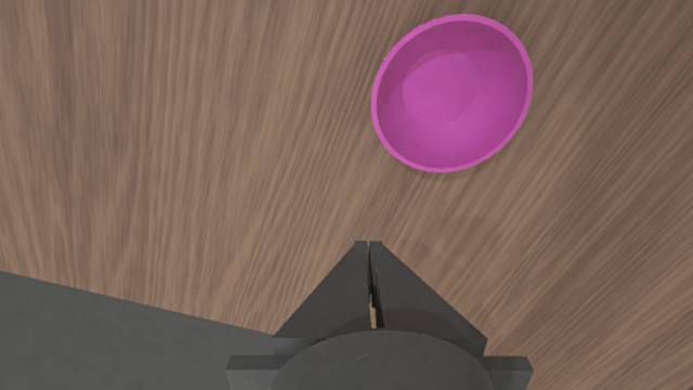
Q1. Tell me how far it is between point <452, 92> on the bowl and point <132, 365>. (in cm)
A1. From point <452, 92> on the bowl to point <132, 365> it is 189.3cm.

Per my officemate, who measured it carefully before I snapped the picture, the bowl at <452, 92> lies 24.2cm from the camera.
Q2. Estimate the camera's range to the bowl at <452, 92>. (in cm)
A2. The camera depth at the bowl at <452, 92> is 24.2cm.

